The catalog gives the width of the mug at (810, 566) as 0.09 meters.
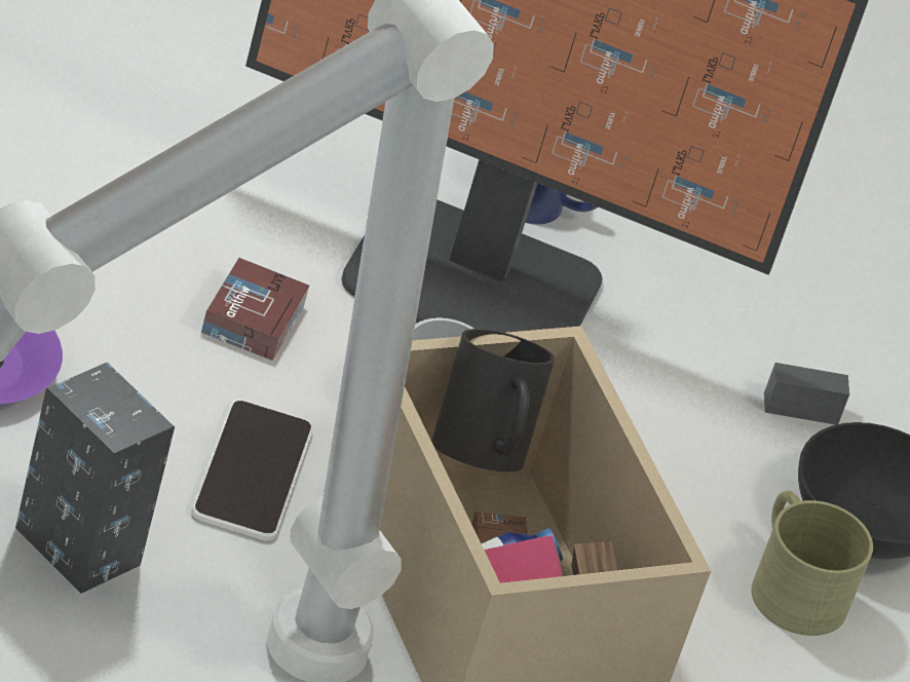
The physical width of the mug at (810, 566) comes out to 0.09 meters.
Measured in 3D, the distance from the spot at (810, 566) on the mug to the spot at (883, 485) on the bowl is 0.24 meters.
